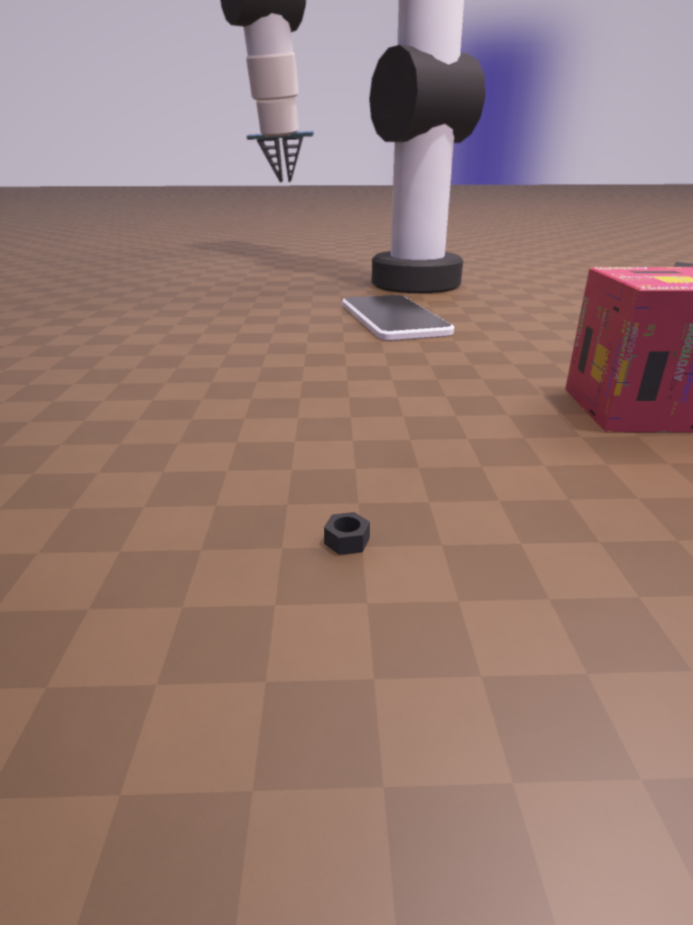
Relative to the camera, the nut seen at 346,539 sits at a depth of 20.7cm.
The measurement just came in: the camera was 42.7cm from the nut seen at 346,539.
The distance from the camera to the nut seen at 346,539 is 42.7cm.
